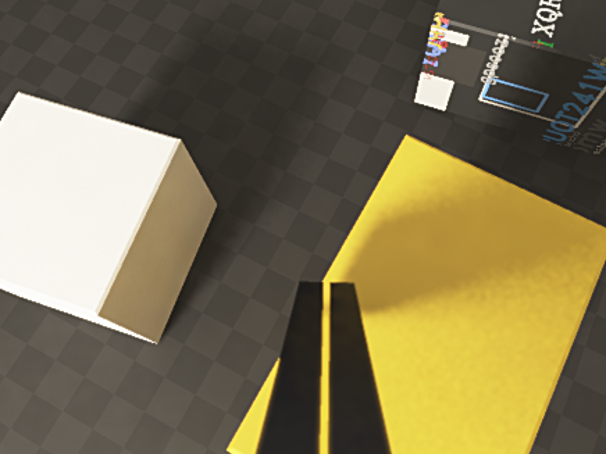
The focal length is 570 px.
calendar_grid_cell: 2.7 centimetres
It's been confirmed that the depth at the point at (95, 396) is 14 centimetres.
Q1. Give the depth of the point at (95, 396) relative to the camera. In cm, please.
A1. 14 centimetres

